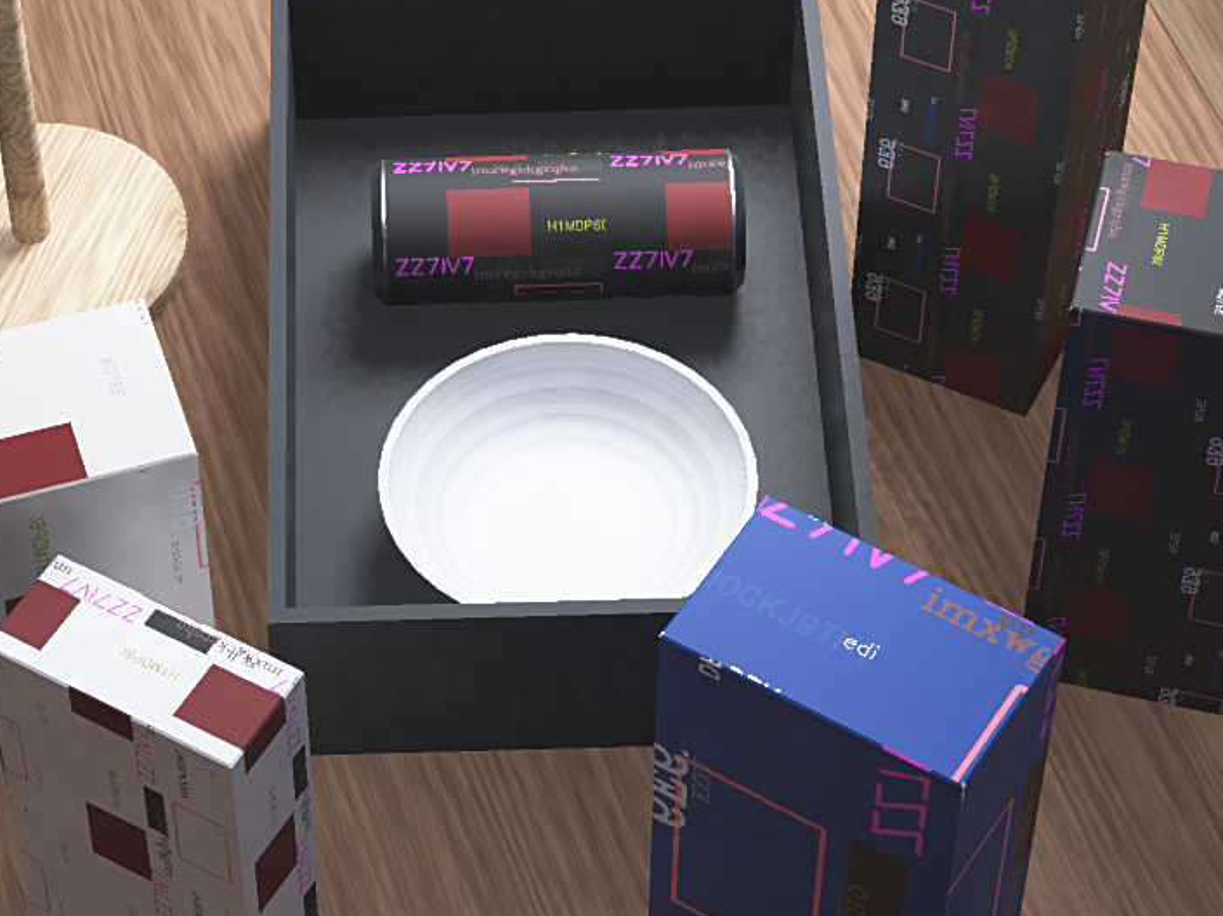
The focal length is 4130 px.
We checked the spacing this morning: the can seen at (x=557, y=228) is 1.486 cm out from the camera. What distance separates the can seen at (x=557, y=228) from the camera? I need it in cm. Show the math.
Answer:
1.486 cm can't be right, so I'll go by the picture.
True span ≈ 5.2 cm
Endpoints: (556, 155), (560, 299)
Apparent span = √((560 - 556)² + (299 - 155)²) = 144 px
Depth = focal length · true span / apparent span = 4130 · 5.2 / 144 = 149.1 cm
